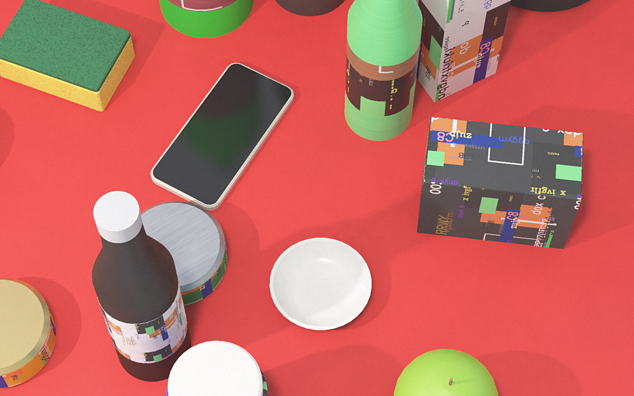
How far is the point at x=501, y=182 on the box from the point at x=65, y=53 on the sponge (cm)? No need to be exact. 40 cm
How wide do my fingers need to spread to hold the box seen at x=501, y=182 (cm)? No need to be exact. 12 cm
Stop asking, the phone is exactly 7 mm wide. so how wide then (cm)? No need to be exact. Roughly 7 cm. The 7 mm figure must have the wrong number or unit.
